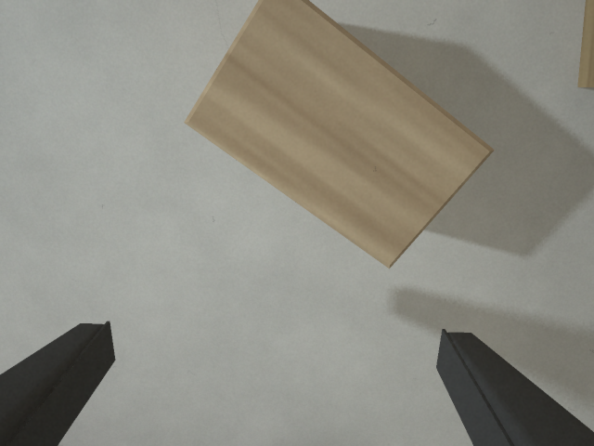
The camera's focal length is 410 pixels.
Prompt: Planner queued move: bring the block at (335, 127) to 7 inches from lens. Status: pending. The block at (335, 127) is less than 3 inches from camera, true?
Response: no

